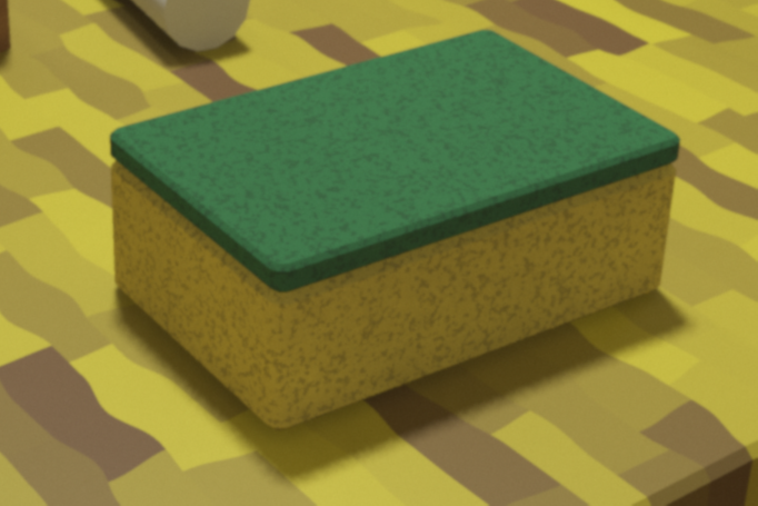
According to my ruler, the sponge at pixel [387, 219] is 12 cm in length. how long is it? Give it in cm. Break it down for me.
Physical size = 12.0 cm (from the question)
So the length is 12.0 cm.
